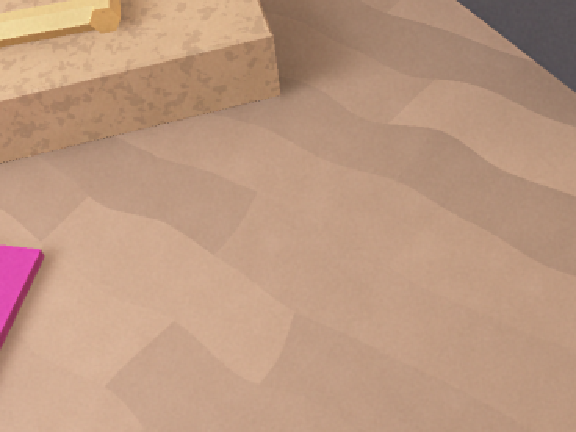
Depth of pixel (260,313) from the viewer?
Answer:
Estimated at 17.8 centimetres.
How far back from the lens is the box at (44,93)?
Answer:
20.5 centimetres from the camera.
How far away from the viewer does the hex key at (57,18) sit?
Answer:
That's 21.3 centimetres.
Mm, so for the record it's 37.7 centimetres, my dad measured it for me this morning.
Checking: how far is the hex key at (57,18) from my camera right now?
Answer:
Depth: 37.7 centimetres.
